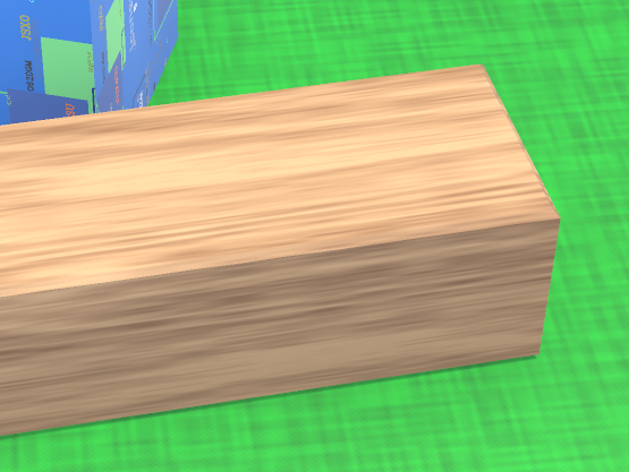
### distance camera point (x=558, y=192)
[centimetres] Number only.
46.8

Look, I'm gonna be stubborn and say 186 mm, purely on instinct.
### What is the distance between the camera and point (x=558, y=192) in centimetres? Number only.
46.8

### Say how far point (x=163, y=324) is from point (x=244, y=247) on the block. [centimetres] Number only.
2.3

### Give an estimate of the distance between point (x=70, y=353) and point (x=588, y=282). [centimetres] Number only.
12.5

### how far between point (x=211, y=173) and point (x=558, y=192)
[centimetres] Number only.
10.3

